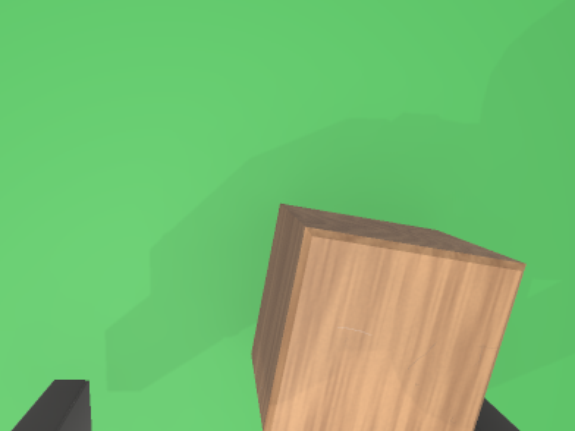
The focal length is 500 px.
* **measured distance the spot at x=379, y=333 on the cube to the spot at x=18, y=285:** 104 millimeters
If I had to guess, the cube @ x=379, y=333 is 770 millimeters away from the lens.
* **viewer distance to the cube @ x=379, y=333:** 105 millimeters
